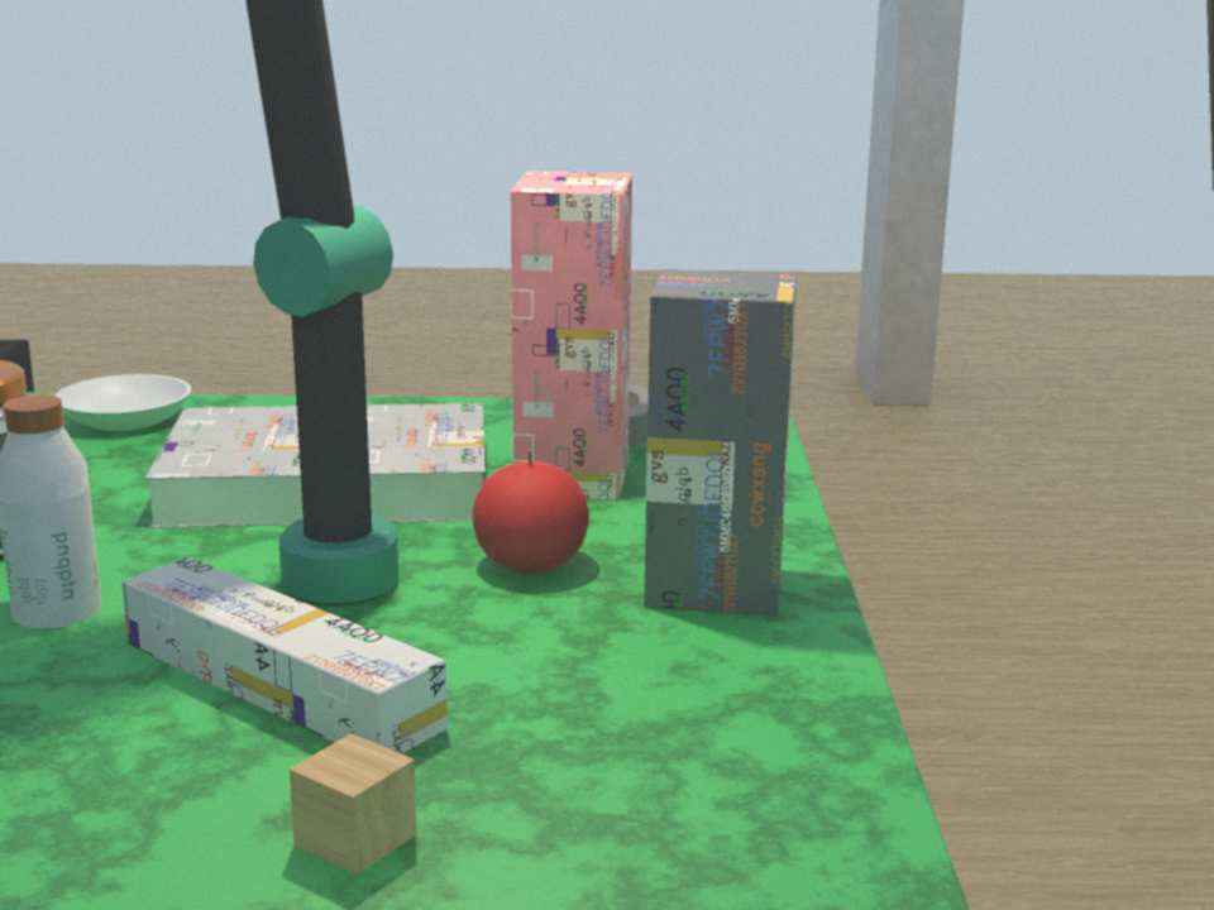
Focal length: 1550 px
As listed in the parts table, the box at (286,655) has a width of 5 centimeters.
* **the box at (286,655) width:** 5 centimeters
